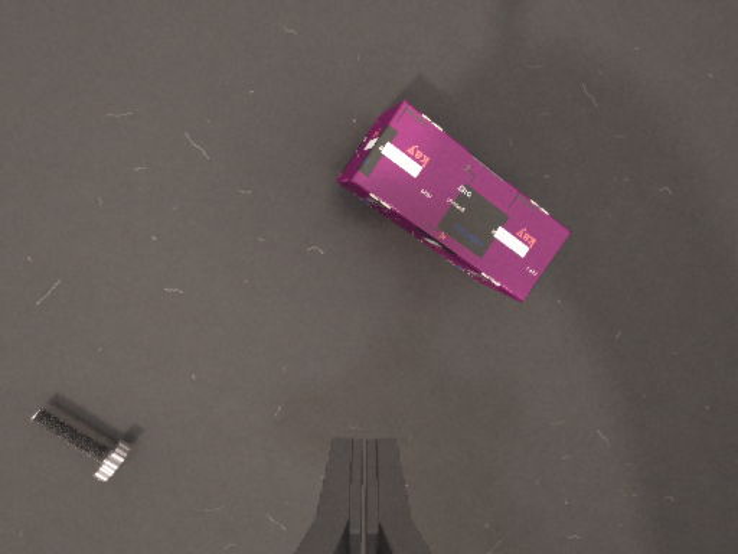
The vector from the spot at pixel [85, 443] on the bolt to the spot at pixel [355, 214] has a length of 0.168 meters.
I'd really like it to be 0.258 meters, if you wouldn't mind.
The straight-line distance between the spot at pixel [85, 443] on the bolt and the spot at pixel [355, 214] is 0.168 meters.
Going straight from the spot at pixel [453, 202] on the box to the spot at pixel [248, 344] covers 0.124 meters.
